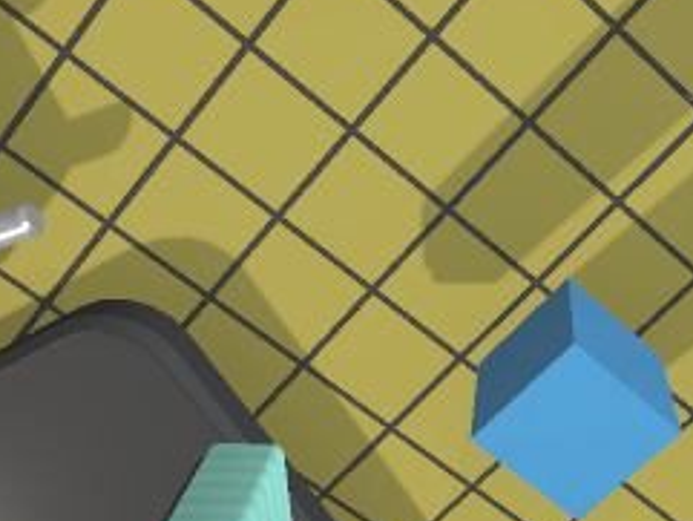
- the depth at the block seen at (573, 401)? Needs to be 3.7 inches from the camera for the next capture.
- 4.2 inches
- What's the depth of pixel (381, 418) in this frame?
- 5.3 inches
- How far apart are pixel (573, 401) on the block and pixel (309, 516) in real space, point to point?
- 2 inches
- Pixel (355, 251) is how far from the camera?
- 4.9 inches
